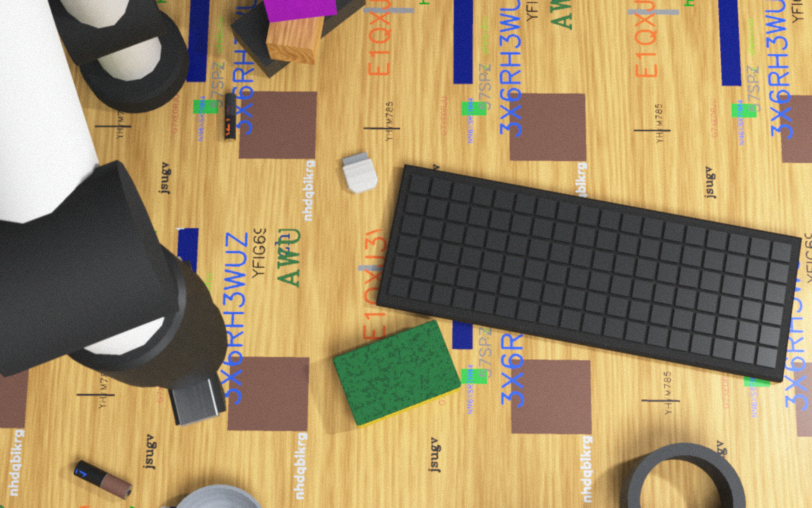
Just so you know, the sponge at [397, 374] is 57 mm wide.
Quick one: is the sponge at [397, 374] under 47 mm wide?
Nope
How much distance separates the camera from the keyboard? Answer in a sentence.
The camera is separated from the keyboard by 1045 mm.
